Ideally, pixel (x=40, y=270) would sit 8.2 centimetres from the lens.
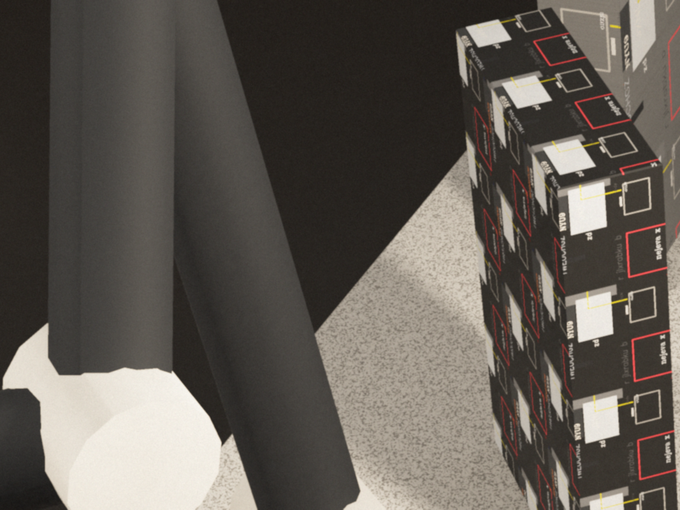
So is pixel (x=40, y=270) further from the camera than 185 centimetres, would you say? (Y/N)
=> Y.
